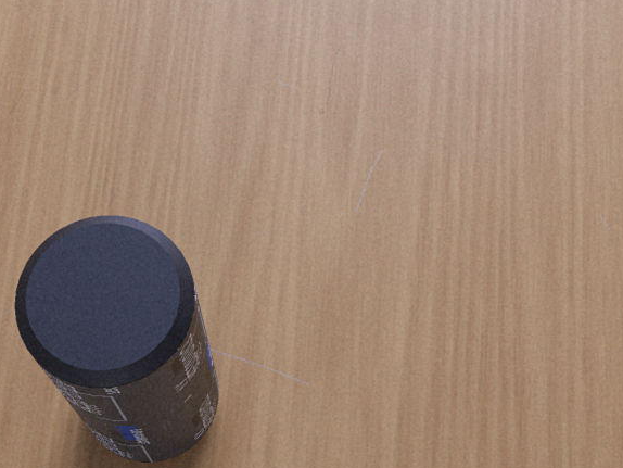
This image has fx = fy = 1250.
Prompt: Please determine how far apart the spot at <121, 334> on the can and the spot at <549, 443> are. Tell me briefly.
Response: Straight line: 20.1 cm.

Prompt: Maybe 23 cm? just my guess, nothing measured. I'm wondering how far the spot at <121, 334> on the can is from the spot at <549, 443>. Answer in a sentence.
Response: That's roughly 20.1 cm.

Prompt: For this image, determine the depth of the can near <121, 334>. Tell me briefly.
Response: Depth: 35.9 cm.

